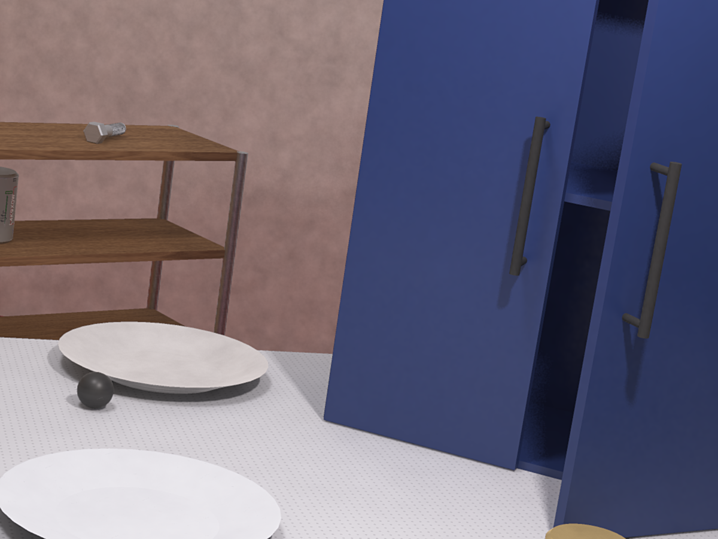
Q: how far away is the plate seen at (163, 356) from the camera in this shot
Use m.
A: Approx. 2m.
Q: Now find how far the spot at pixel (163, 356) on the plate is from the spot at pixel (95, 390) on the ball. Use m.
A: Approx. 0.23m.
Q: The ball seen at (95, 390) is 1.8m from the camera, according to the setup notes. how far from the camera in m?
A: 1.8m.
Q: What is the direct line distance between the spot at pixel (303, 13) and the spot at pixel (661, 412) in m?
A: Approx. 2.84m.
